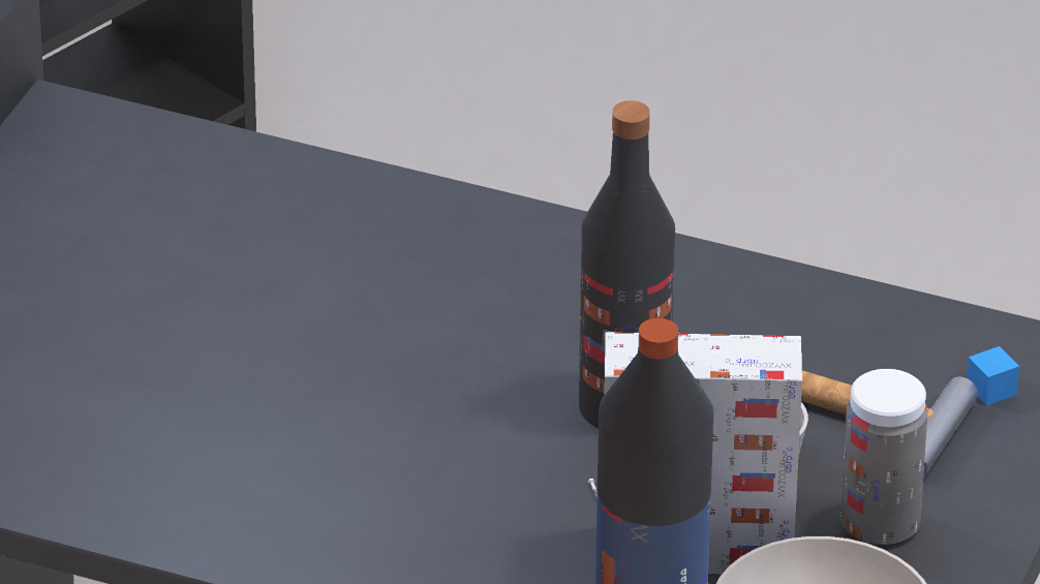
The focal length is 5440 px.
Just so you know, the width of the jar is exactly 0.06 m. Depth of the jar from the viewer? Depth: 4.15 m.
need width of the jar 0.06 m wide.
